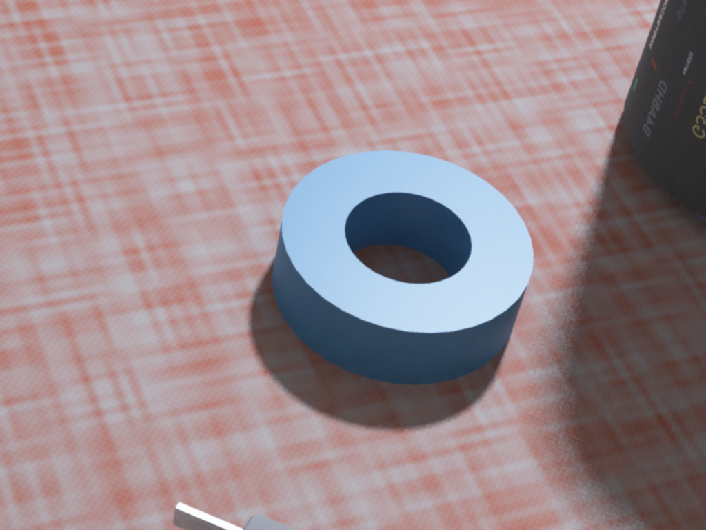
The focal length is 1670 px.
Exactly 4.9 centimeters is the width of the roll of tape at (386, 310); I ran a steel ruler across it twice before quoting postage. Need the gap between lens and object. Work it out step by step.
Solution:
Actual span: about 4.9 cm, as given
Edge pixels: (278, 243), (525, 292)
Apparent span = sqrt((525 - 278)^2 + (292 - 243)^2) = 252 px
Depth = focal length * actual span / apparent span = 1670 * 4.9 / 252 = 32.5 cm
